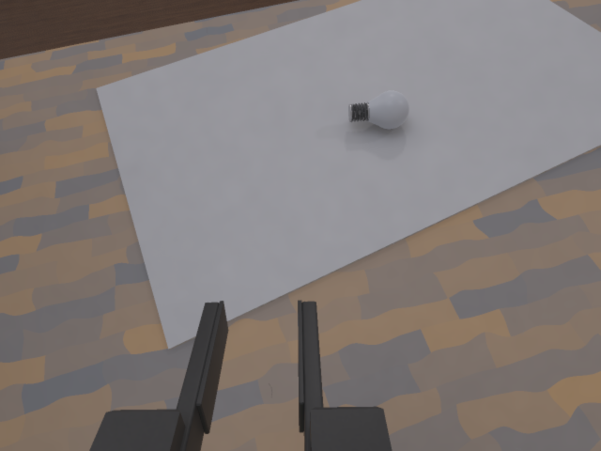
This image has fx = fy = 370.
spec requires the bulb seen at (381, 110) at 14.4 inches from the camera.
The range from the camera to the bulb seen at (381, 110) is 12.7 inches.
